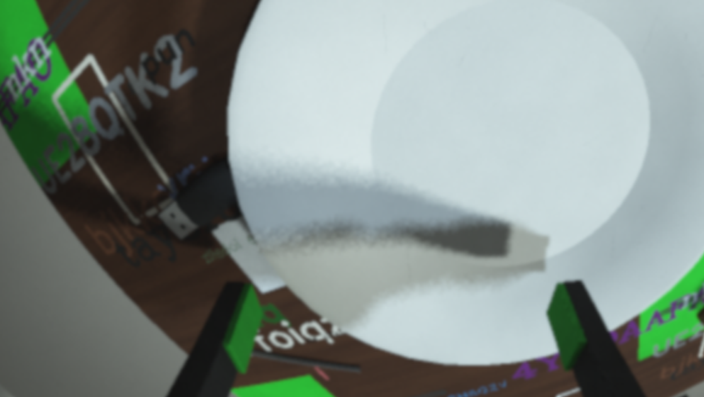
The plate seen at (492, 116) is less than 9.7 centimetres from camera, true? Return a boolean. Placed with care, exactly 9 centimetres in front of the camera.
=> true
